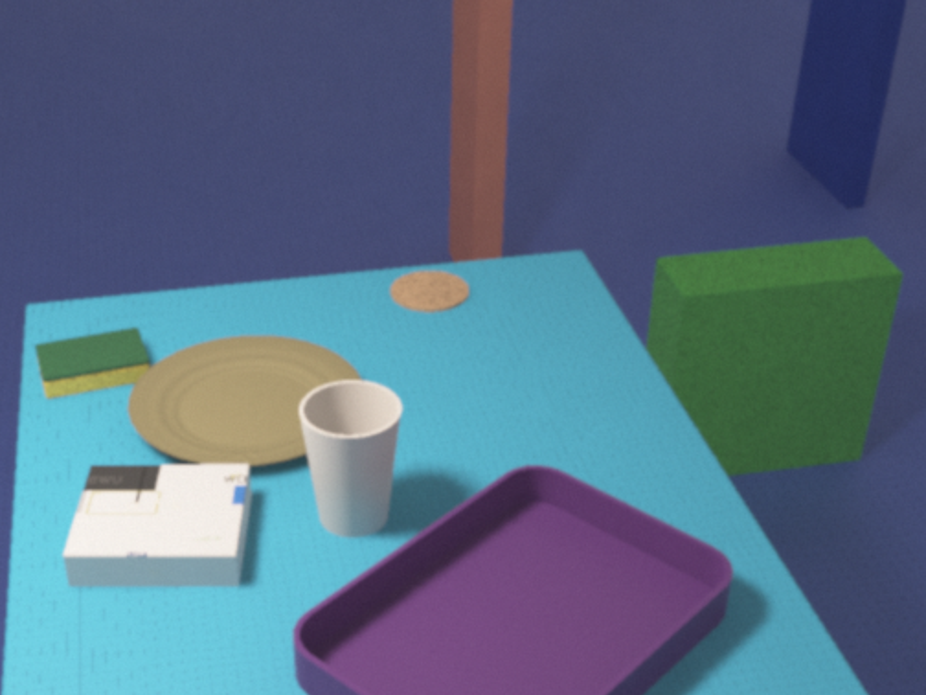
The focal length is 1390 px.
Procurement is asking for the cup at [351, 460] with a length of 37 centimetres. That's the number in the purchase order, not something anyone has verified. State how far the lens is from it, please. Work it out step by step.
Real span ≈ 13.1 cm
Edges: (350, 381), (350, 535)
Span in pixels = 535 − 381 = 154 px
Depth = focal length × real span / span in pixels = 1390 × 13.1 / 154 = 118.2 cm
